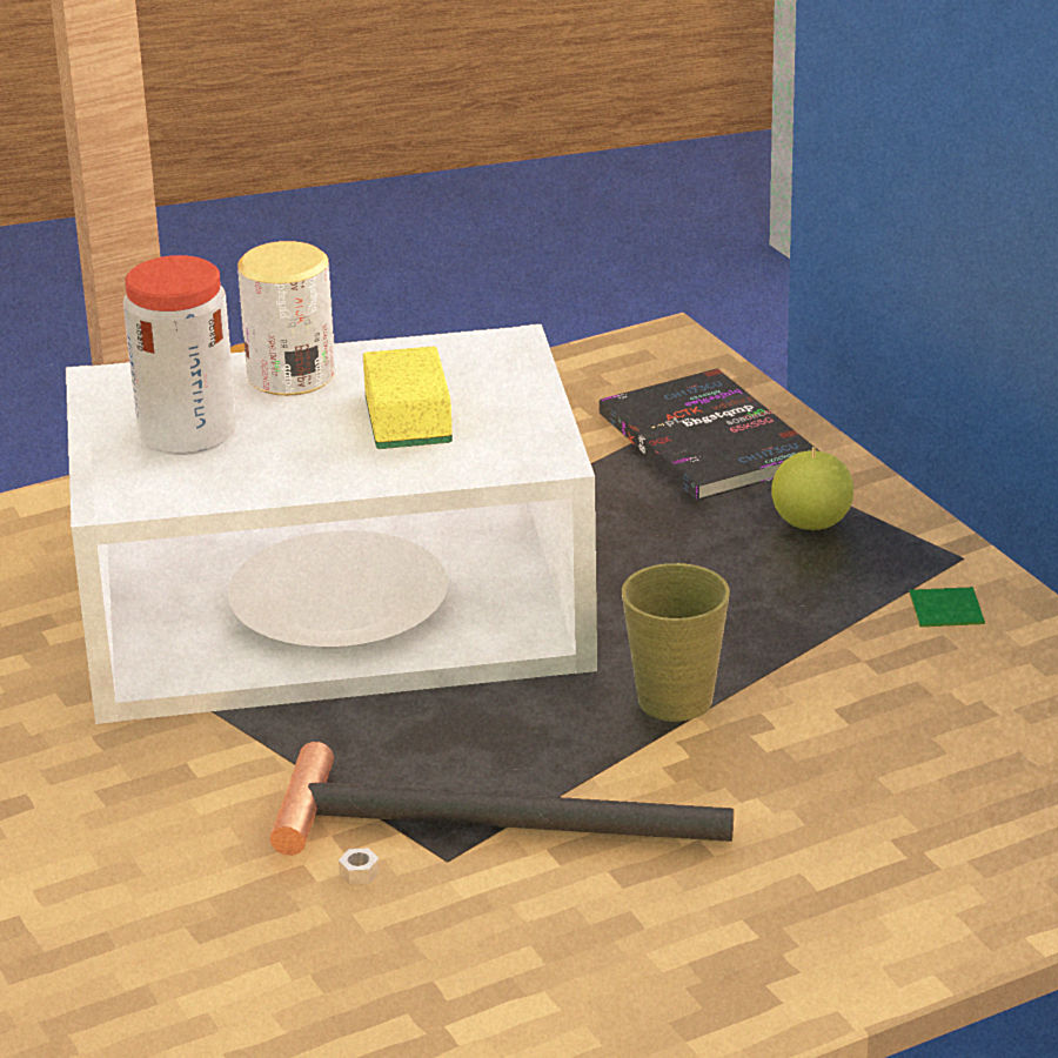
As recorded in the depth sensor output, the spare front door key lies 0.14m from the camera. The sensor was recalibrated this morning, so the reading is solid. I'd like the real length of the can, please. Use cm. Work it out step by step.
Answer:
Distance ~ 237.8 cm
Edge pixels: (281, 242), (293, 395)
Apparent span = sqrt((293 - 281)**2 + (395 - 242)**2) = 153 px
Focal length ~ 2880 px
Real span = distance * apparent span / focal length = 237.8 * 153 / 2880 = 12.6 cm
